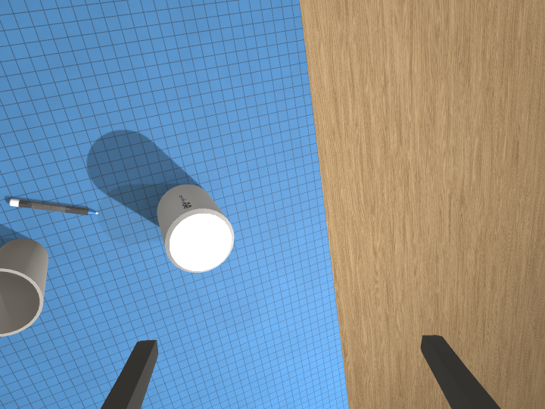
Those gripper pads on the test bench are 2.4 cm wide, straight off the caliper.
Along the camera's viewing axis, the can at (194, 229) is 38.7 cm out.
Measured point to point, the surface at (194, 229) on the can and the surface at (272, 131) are 18.8 cm apart.
